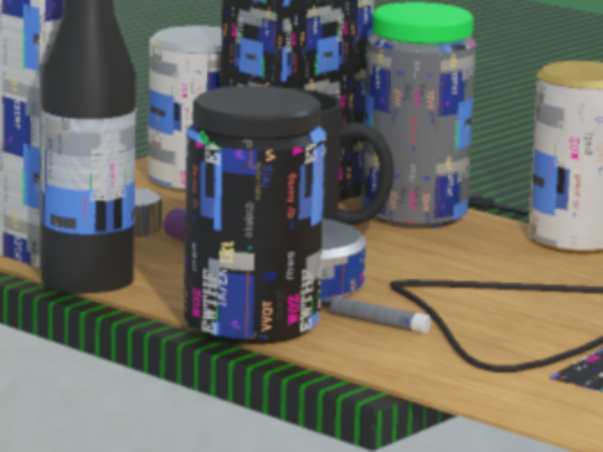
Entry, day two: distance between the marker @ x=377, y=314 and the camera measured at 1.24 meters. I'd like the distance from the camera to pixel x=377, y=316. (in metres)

1.24 meters.

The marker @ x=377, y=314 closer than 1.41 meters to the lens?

Yes.

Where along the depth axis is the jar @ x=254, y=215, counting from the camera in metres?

1.19 meters.

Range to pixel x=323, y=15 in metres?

1.4 meters.

